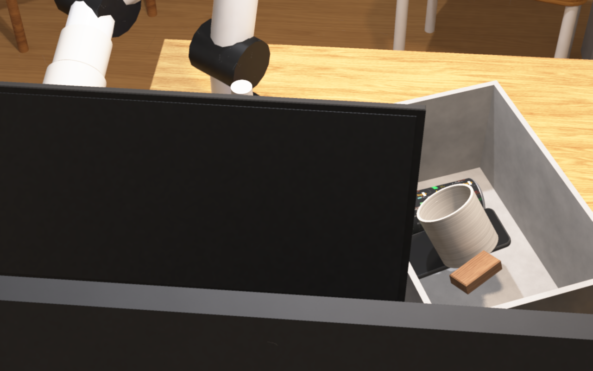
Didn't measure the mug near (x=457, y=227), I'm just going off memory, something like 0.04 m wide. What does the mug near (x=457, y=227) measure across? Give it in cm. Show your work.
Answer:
Distance from the camera ≈ 128.7 cm
Edges: (430, 240), (484, 211)
Span in the image = sqrt((484 - 430)^2 + (240 - 211)^2) = 61 px
Focal length ≈ 1000 px
Actual span = distance from the camera * span in the image / focal length = 128.7 * 61 / 1000 = 7.9 cm
